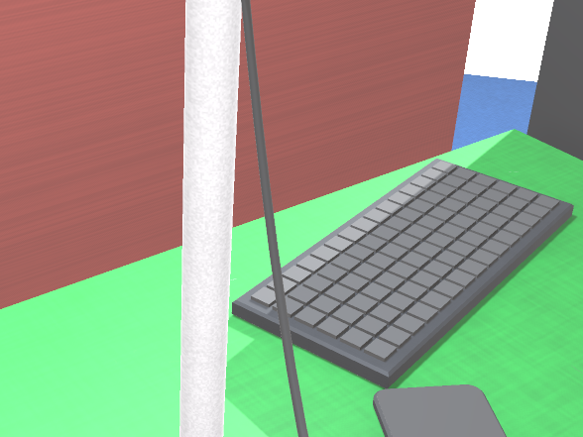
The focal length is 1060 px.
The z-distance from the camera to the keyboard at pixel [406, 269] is 81cm.
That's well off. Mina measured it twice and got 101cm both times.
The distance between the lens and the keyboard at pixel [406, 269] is 101cm.
